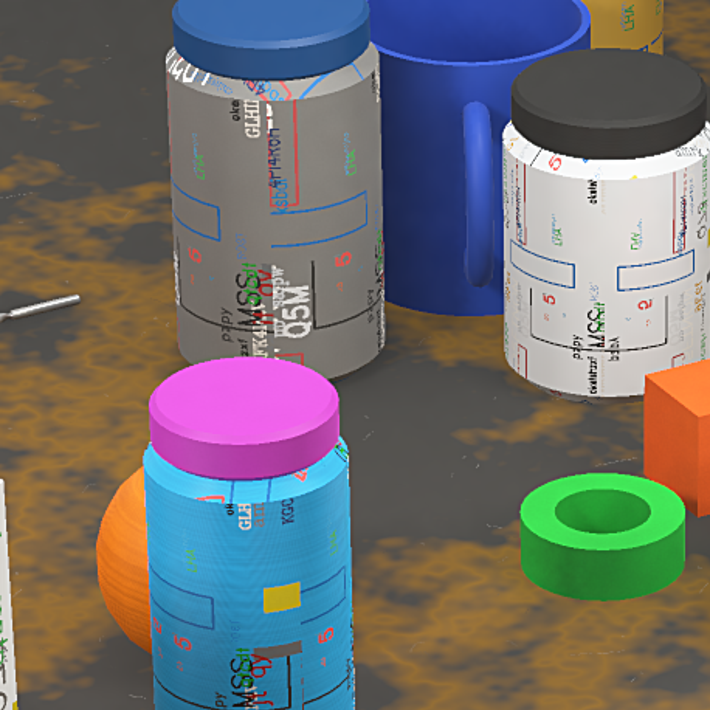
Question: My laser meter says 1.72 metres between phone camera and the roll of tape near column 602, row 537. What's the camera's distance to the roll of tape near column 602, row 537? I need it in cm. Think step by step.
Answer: Depth ≈ 172.0 cm (given)
So the depth is 172.0 cm.
